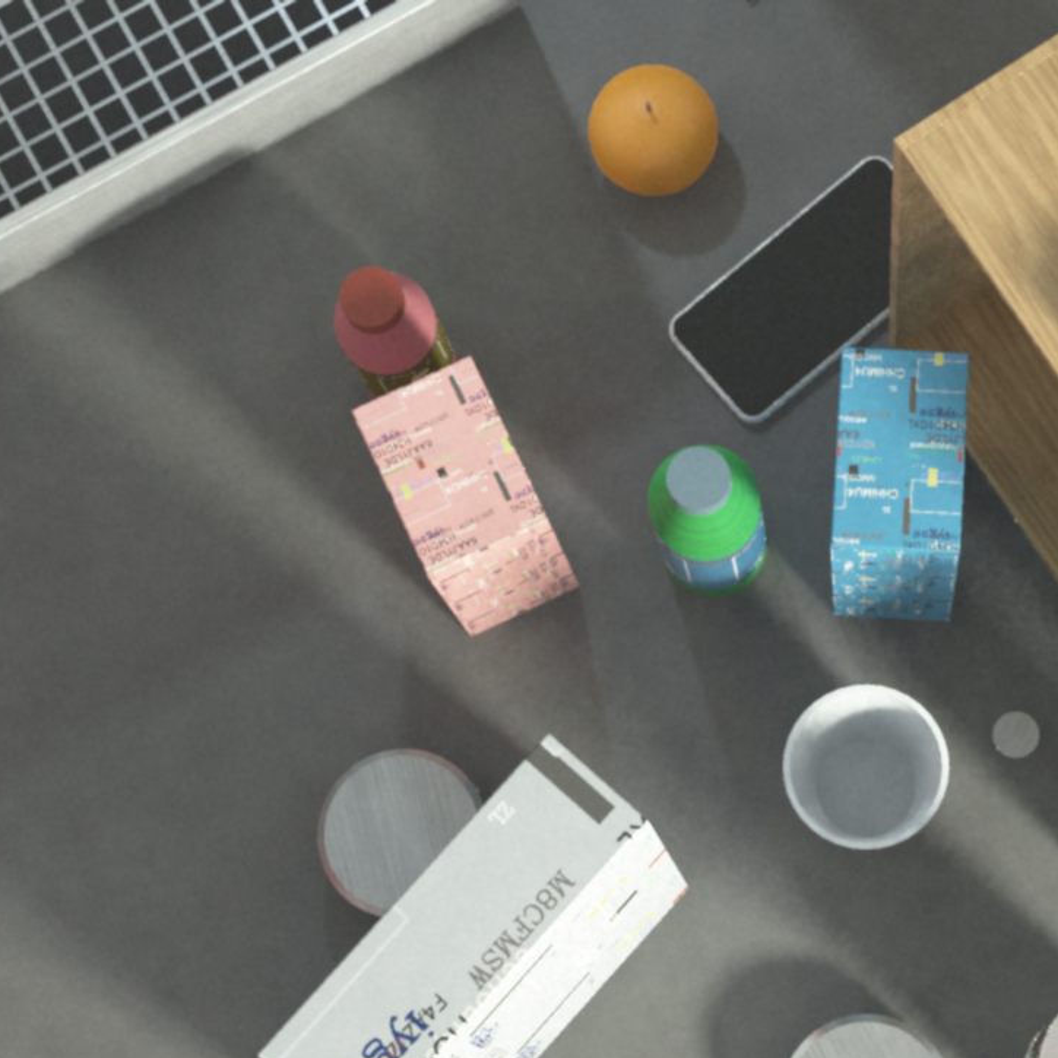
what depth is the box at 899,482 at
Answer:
138 centimetres
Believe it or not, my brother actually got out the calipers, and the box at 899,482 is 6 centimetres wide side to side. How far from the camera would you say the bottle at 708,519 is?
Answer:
147 centimetres
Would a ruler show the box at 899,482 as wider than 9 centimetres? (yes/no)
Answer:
No
